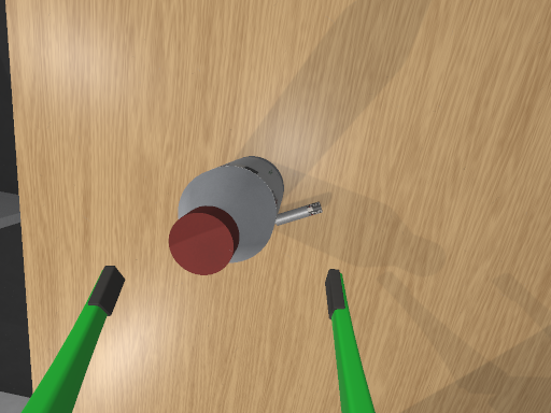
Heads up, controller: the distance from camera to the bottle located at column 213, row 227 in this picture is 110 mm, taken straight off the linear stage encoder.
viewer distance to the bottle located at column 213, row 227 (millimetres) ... 110
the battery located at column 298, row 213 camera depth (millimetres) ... 226
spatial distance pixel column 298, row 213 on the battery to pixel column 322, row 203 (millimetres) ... 22
